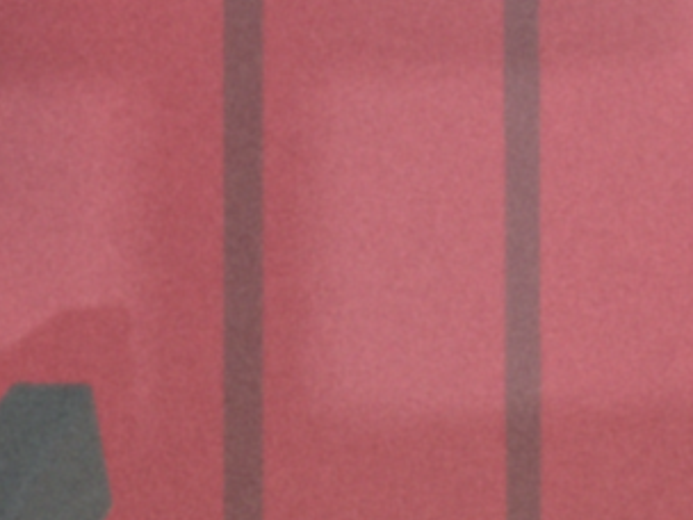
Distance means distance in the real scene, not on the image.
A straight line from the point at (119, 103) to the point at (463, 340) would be 38 millimeters long.
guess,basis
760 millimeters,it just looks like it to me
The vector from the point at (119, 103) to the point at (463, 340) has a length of 38 millimeters.
